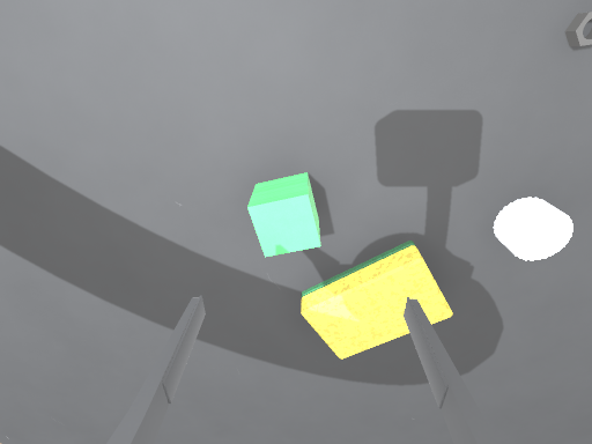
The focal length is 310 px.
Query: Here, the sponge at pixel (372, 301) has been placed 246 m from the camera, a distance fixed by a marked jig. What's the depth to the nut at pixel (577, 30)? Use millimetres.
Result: 172 mm.
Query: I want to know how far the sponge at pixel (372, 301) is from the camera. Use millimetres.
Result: I think there's been a mix-up: it looks like 246 mm, not 246 m.
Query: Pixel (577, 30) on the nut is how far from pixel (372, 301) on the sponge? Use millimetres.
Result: 206 mm.
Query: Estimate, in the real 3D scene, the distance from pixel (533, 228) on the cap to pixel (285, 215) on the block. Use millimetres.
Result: 172 mm.
